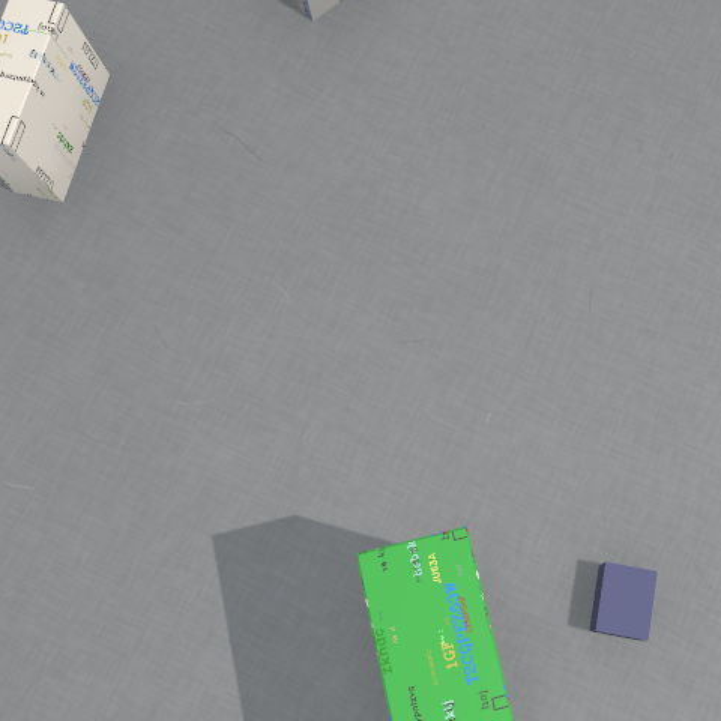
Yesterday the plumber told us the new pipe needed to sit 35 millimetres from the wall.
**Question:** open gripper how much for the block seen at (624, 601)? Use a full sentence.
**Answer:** The width of the block seen at (624, 601) is 27 millimetres.

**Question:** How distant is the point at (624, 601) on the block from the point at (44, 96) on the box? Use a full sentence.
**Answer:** The Euclidean distance from the point at (44, 96) on the box to the point at (624, 601) on the block measures 394 millimetres.

